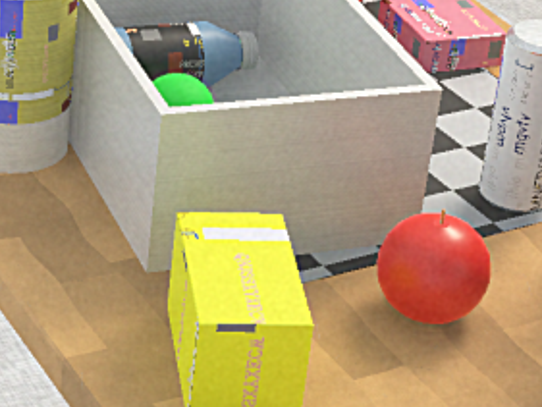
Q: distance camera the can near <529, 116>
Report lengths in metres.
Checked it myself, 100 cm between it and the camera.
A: It's 1 metre away.
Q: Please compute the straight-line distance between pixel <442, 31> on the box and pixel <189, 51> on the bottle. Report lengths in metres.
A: It comes to 0.17 metres.
